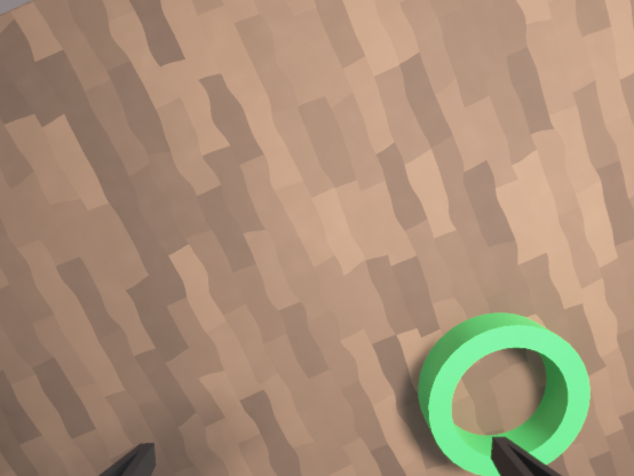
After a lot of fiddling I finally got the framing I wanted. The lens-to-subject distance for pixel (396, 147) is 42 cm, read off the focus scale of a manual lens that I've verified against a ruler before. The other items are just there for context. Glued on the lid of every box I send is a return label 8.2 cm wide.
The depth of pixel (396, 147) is 42 cm.
